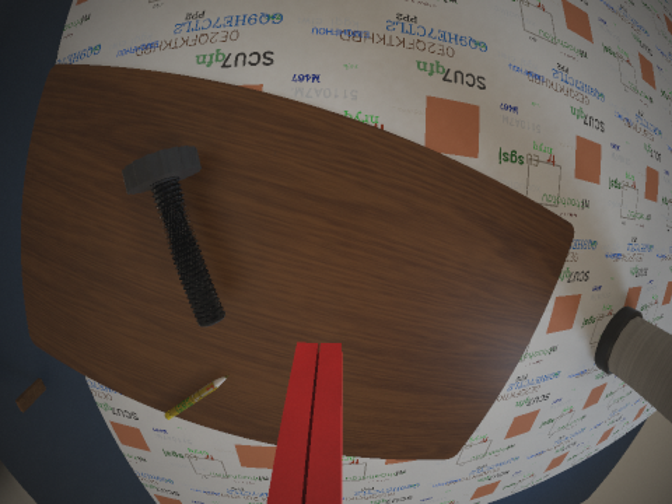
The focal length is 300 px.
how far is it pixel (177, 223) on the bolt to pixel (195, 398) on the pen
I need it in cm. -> 15
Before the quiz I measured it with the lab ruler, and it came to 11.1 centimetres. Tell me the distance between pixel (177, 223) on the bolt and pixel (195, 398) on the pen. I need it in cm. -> 11.1
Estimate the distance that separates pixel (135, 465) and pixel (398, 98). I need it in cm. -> 34.6
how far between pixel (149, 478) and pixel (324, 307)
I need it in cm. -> 25.1
